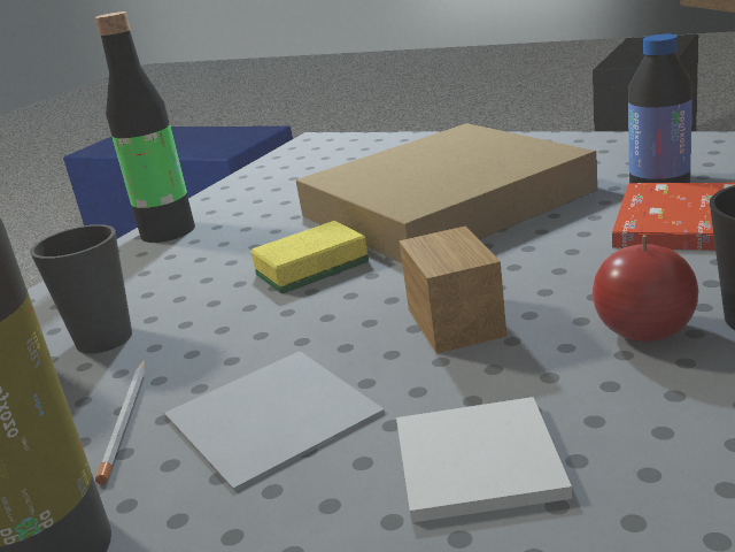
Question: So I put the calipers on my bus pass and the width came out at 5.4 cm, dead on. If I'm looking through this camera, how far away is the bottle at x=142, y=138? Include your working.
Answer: True size ~ 5.8 cm
Endpoints: (111, 134), (167, 118)
Size in pixels = sqrt((167 - 111)**2 + (134 - 118)**2) = 58 px
Focal length ~ 820 px
Distance = focal length * true size / size in pixels = 820 * 5.8 / 58 = 82.0 cm
